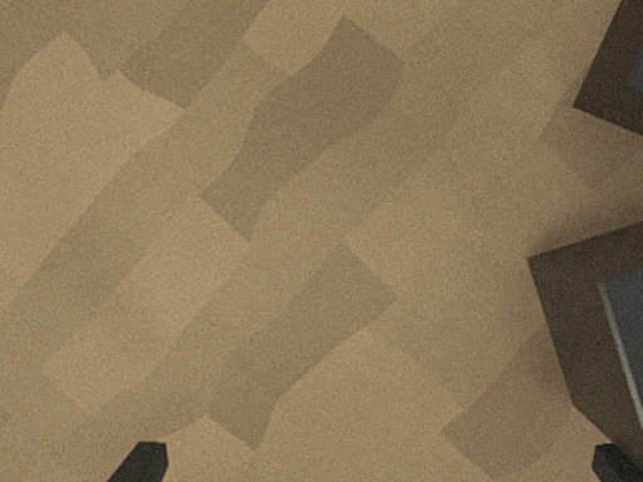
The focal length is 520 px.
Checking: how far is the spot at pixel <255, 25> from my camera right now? 12.7 cm.
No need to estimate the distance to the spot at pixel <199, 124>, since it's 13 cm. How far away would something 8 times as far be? 104 cm.
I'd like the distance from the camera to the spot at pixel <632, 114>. 11.3 cm.
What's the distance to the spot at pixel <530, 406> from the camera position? 13 cm.
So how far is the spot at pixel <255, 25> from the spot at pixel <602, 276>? 9.5 cm.
